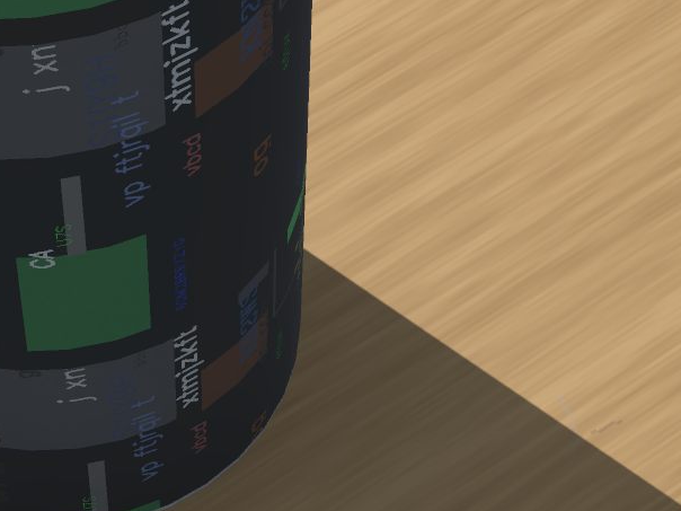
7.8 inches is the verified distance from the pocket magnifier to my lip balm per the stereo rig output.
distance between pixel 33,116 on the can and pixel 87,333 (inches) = 1.7
